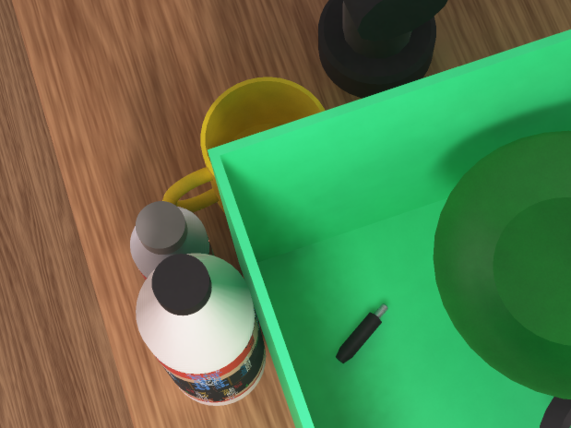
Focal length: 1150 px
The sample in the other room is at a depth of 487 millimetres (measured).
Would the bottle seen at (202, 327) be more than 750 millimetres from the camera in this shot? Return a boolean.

false

